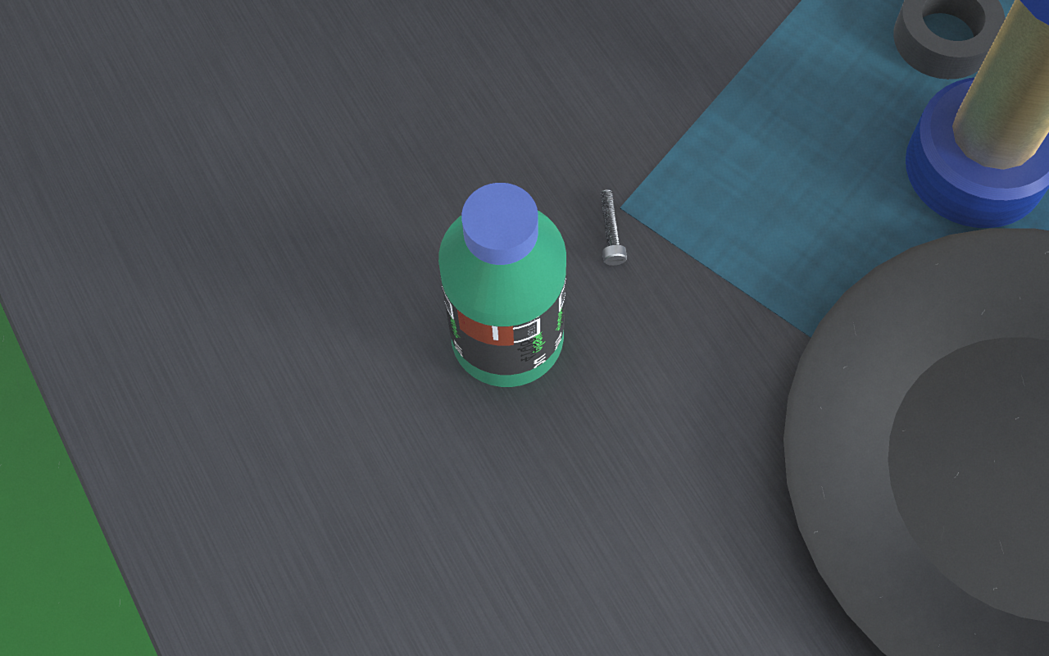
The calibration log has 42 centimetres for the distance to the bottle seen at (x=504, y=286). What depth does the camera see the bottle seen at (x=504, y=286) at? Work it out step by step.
Depth ≈ 42.0 cm (as stated)
So the depth is 42.0 cm.
